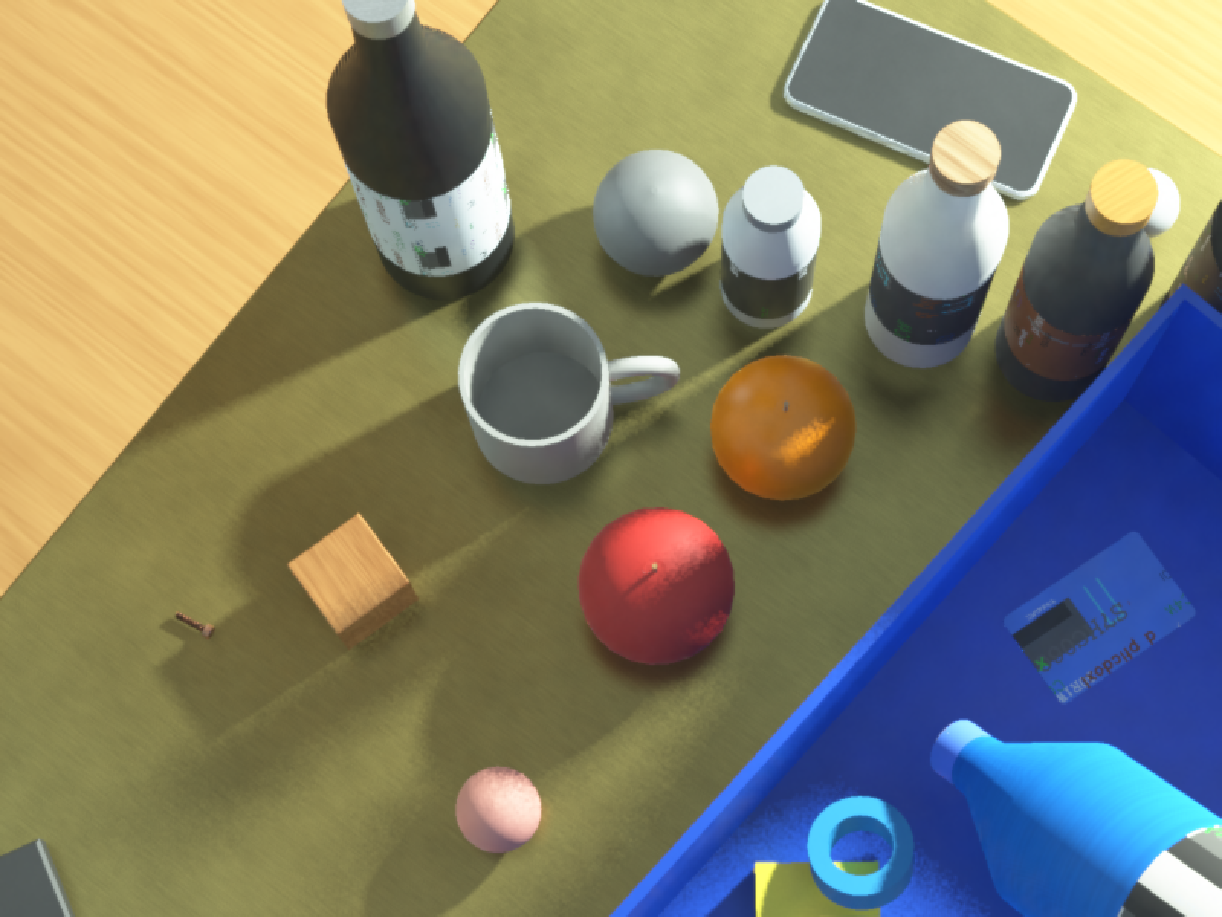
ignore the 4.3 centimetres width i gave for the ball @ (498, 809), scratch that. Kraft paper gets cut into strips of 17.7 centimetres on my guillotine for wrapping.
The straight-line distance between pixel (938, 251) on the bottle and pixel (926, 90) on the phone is 21.2 centimetres.
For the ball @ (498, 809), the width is 4.2 centimetres.
